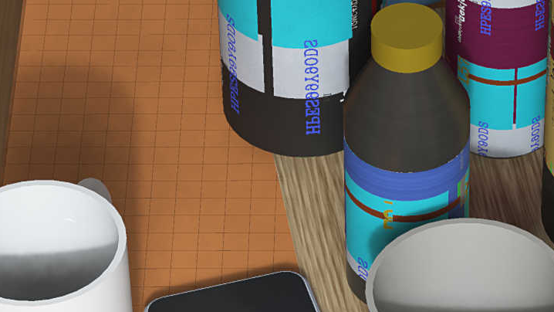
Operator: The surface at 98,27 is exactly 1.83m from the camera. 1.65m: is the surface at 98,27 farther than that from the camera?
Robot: Yes
